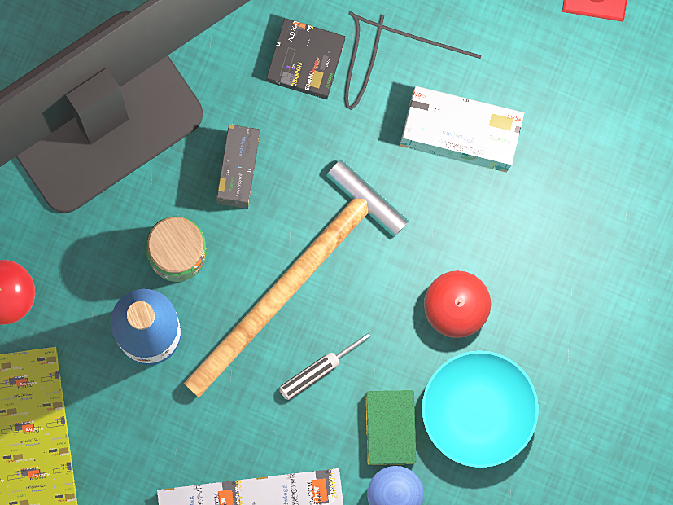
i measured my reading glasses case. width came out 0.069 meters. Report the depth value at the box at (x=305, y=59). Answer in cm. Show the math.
True span ≈ 7.6 cm
Endpoints: (275, 49), (336, 68)
Span in pixels = √((336 − 275)² + (68 − 49)²) = 64 px
Focal length ≈ 3030 px
Distance from the camera = focal length × true span ÷ span in pixels = 3030 × 7.6 ÷ 64 = 359.8 cm
